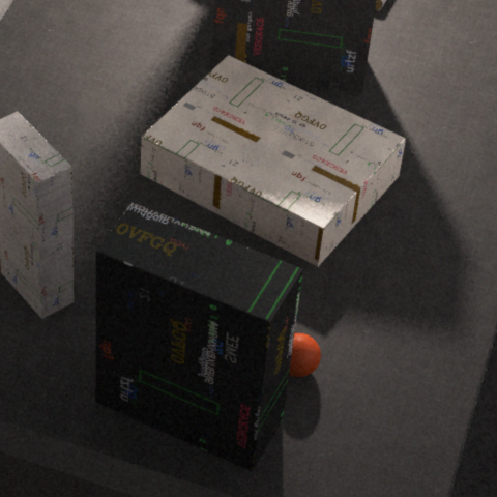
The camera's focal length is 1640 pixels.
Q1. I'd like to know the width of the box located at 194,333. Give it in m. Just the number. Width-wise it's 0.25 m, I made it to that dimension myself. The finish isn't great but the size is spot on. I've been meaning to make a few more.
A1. 0.25

